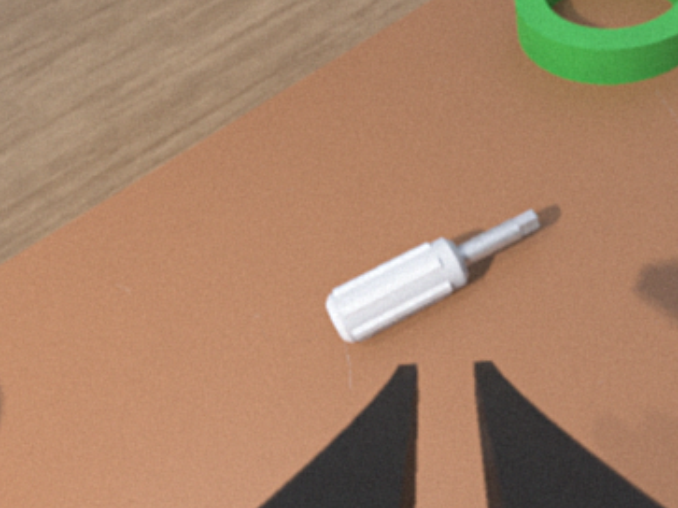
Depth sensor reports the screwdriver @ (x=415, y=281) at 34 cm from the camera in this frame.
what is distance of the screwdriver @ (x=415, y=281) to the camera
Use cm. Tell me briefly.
Along the camera's viewing axis, the screwdriver @ (x=415, y=281) is 34 cm out.
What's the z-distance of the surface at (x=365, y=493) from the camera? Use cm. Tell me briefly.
Measured from the camera, the surface at (x=365, y=493) is 11.5 cm away.
